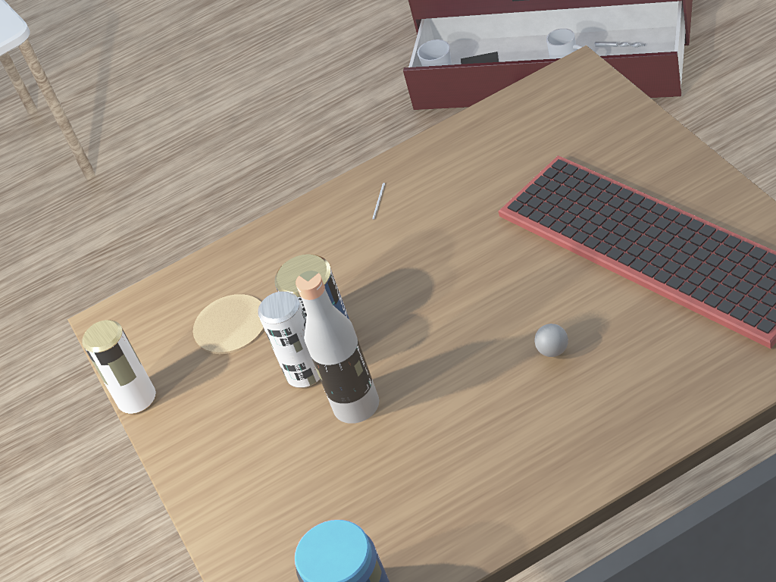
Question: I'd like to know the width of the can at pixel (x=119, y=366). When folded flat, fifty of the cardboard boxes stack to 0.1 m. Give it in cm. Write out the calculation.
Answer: Depth ≈ 181.3 cm
Edges: (100, 376), (137, 356)
Apparent size = √((137 − 100)² + (376 − 356)²) = 42 px
Focal length ≈ 1430 px
Real size = depth × apparent size / focal length = 181.3 × 42 / 1430 = 5.3 cm
